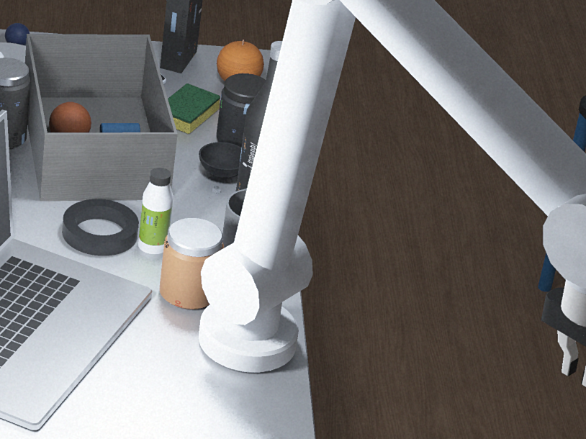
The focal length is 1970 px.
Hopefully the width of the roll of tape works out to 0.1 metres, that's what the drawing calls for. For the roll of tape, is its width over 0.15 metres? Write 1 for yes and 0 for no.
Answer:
0
